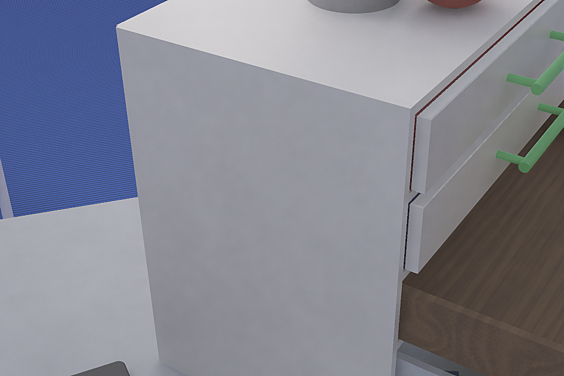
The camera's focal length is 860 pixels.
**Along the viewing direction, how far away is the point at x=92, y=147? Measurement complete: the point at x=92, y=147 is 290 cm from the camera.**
290 cm.

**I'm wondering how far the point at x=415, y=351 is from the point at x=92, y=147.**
217.9 cm.

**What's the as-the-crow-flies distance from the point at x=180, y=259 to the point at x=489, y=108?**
34.9 cm.

